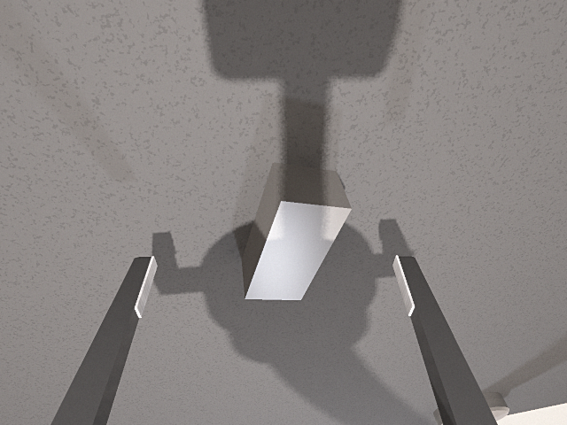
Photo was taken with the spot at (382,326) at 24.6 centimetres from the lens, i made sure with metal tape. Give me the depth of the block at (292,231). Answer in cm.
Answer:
13.1
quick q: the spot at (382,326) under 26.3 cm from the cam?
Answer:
yes
